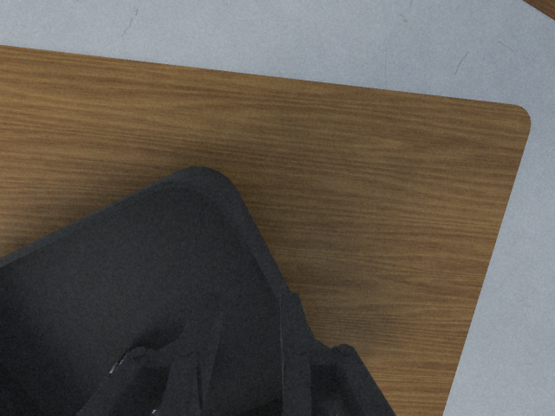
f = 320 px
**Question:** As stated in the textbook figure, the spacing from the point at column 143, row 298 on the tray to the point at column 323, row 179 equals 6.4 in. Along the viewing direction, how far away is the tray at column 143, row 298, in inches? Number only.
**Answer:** 9.7

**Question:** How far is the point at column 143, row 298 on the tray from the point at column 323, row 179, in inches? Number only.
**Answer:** 6.4

